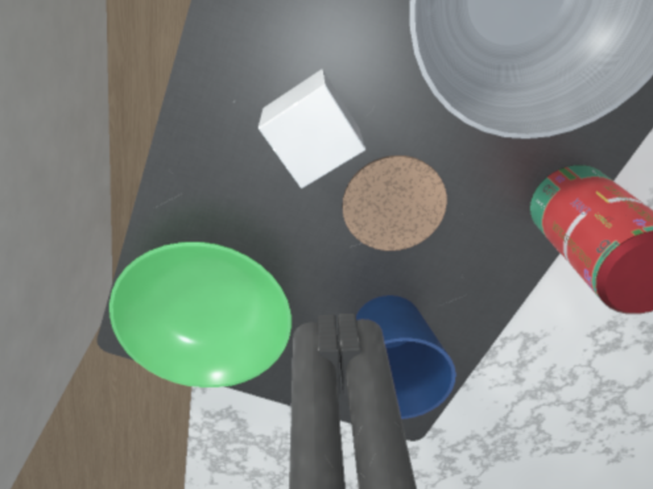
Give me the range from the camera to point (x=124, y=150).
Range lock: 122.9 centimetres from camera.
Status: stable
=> 122.9 centimetres
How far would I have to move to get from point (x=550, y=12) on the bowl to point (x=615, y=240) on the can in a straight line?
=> roughly 16.8 centimetres
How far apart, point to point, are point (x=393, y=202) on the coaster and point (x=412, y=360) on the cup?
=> roughly 16 centimetres
